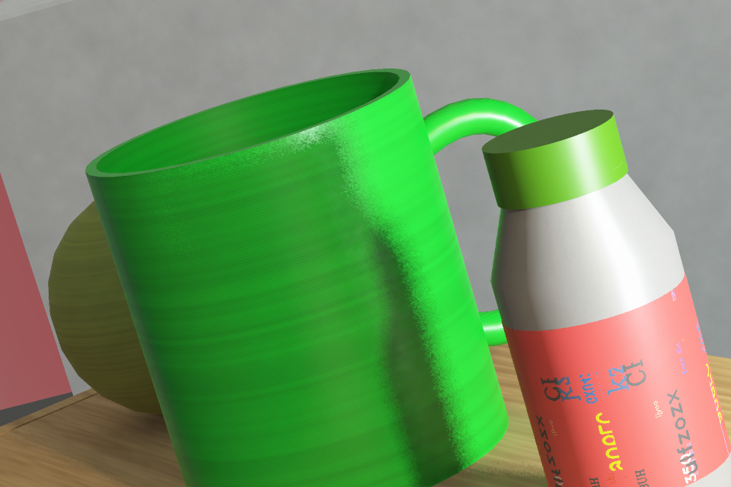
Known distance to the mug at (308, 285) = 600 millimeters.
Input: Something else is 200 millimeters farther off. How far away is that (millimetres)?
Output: 800 millimeters
